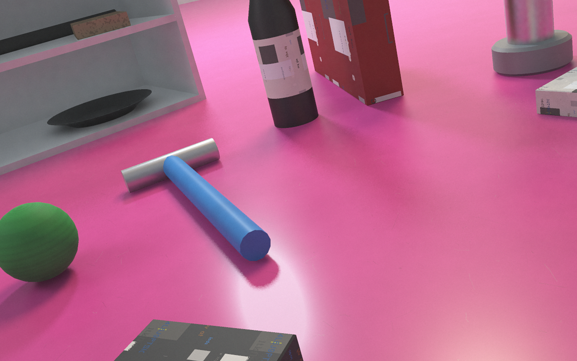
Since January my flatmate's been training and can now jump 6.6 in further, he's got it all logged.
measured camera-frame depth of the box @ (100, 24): 35.4 in
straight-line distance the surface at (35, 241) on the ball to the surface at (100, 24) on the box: 21.8 in
